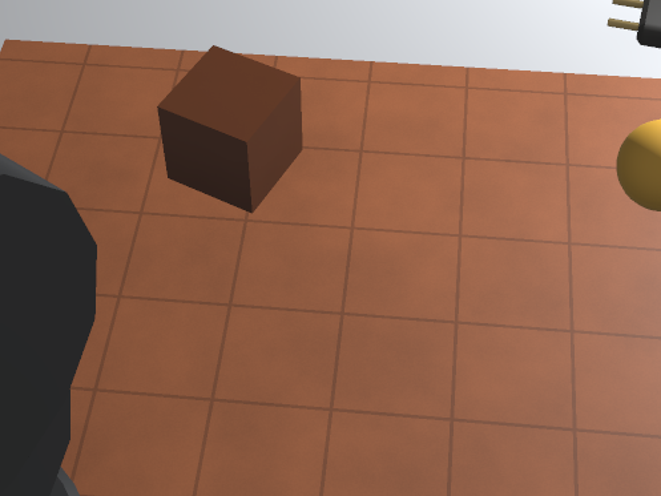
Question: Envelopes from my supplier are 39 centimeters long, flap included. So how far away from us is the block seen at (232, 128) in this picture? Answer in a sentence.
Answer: That's 58.2 centimeters.

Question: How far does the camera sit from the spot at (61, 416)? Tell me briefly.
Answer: 39.1 centimeters, roughly.

